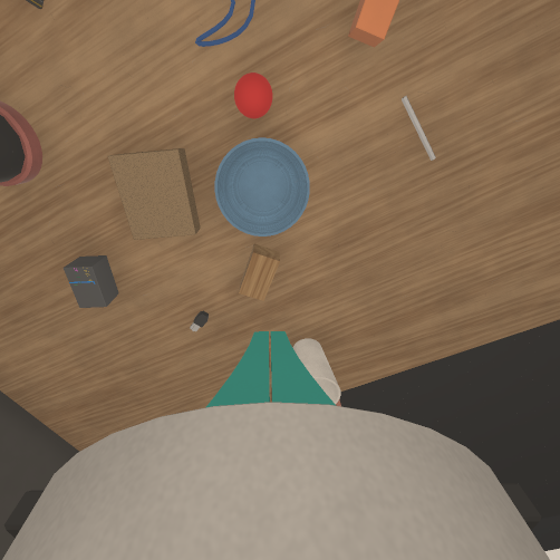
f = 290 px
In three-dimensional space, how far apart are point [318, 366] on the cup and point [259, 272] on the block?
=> Approx. 156mm.
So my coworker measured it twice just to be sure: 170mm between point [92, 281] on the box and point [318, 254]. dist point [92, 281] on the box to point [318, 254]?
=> 170mm.
